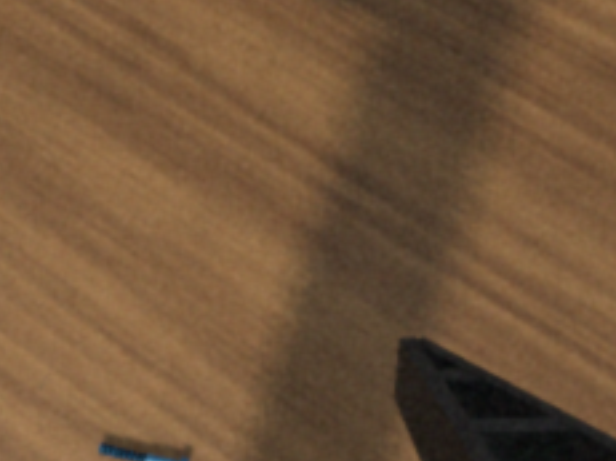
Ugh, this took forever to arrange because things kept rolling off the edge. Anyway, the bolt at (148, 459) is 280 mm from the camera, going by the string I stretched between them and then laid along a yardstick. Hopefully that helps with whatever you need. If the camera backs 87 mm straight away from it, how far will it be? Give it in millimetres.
367
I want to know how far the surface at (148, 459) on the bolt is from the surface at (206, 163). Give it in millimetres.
119
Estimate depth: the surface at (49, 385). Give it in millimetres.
286
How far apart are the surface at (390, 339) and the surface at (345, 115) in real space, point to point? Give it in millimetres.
93
